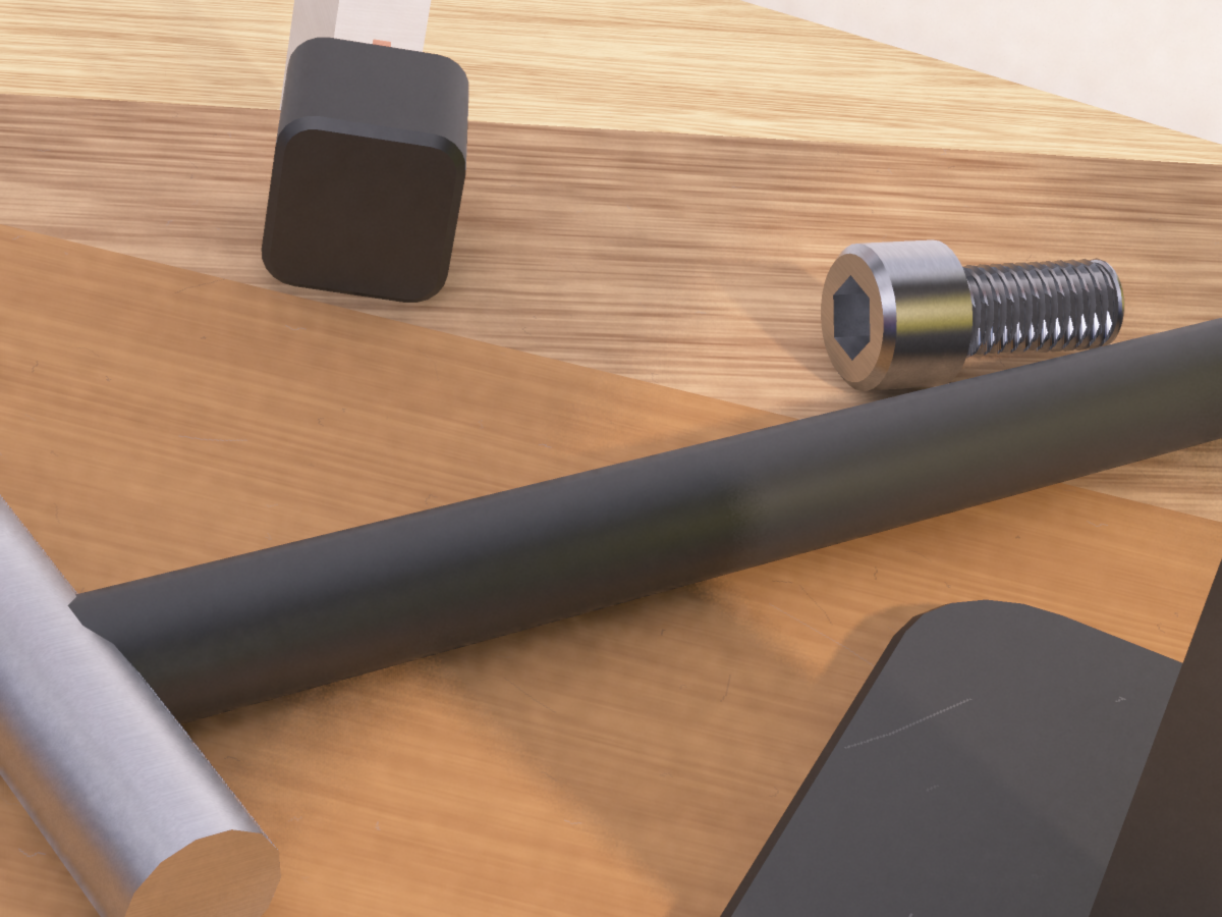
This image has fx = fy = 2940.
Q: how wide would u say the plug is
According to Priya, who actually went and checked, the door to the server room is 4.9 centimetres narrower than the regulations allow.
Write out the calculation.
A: Depth ≈ 59.6 cm
Opposite edges: (274, 154), (463, 181)
Size in the image = sqrt((463 - 274)^2 + (181 - 154)^2) = 191 px
Actual size = depth * size in the image / focal length = 59.6 * 191 / 2940 = 3.9 cm
